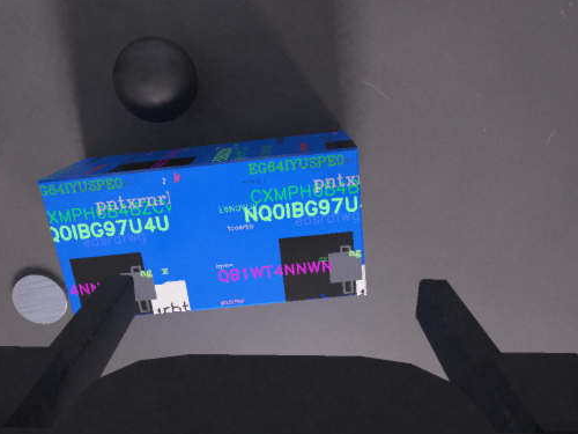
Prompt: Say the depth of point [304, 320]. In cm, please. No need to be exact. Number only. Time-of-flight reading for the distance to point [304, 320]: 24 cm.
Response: 24

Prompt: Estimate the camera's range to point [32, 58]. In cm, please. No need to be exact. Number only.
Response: 20

